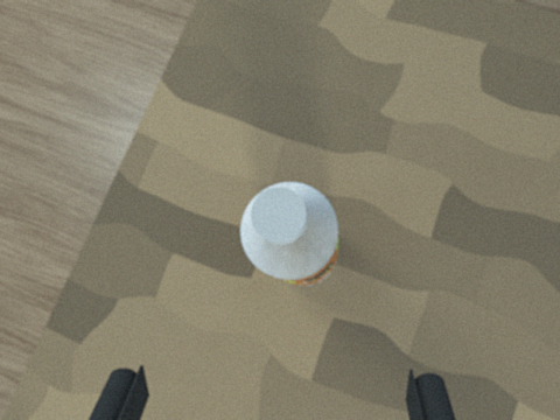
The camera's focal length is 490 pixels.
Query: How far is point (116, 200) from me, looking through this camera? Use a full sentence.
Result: The range from the camera to point (116, 200) is 47.8 cm.
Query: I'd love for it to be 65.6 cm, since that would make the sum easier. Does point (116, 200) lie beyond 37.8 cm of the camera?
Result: Yes
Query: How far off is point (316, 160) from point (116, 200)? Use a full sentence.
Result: In the real scene, point (116, 200) and point (316, 160) are separated by 19.7 cm, point to point.
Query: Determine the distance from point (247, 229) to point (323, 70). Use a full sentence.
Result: The segment joining point (247, 229) and point (323, 70) has a length of 23.5 cm.
